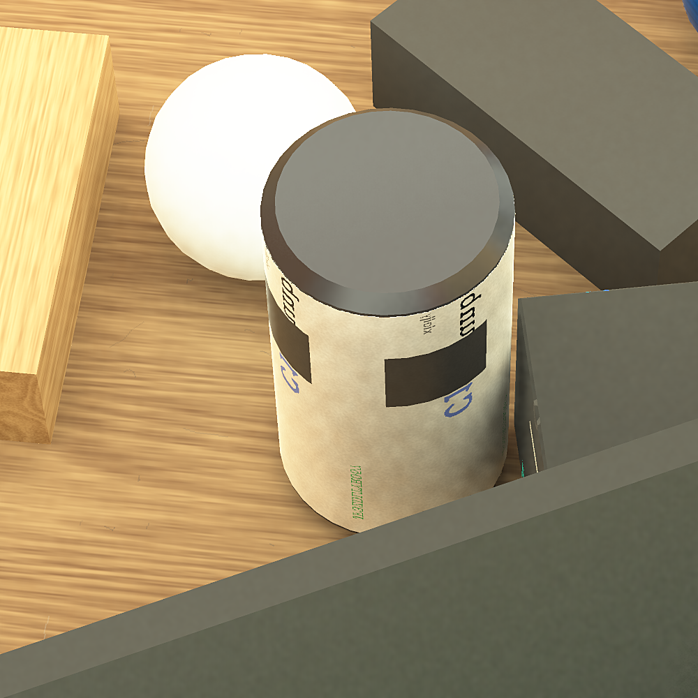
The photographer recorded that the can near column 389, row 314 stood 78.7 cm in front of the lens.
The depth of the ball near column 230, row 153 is 88.6 cm.
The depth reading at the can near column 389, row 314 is 78.7 cm.
